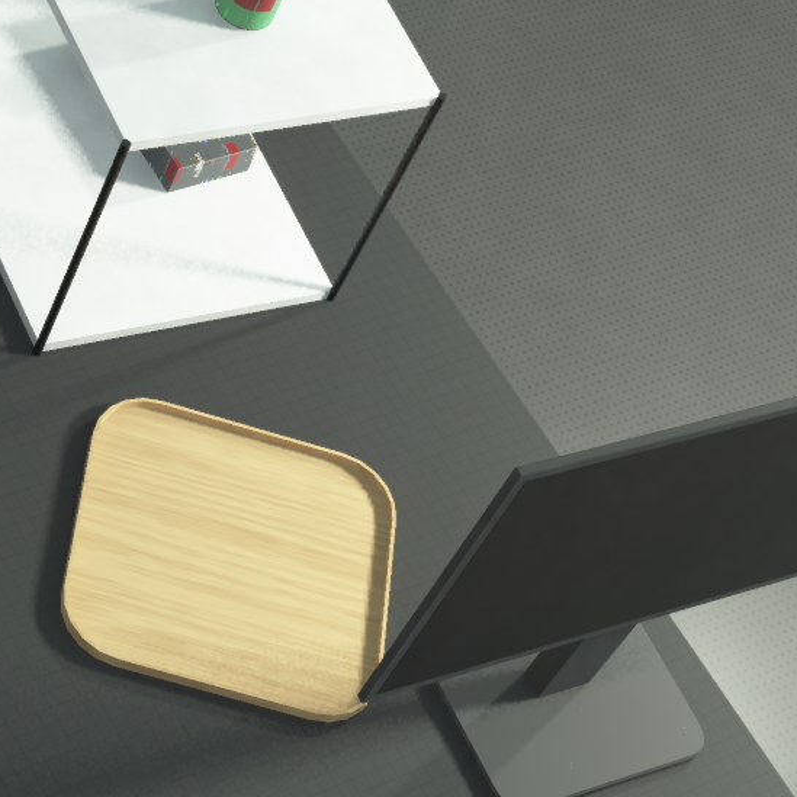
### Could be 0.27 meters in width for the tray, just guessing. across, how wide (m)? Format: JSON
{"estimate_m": 0.28}

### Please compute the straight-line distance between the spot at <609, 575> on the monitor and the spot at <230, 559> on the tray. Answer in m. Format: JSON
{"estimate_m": 0.36}

